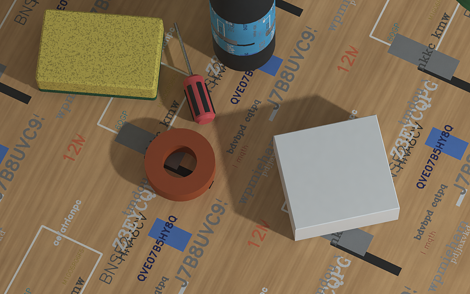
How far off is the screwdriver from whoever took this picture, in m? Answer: 1.95 metres, roughly.
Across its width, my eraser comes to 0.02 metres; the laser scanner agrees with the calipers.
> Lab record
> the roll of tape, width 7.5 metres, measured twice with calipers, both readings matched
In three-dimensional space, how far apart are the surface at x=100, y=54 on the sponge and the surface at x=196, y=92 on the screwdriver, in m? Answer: My estimate is 0.1 metres.
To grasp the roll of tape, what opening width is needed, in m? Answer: It looks closer to 0.06 metres, so I'd double-check that 7.5 metres.
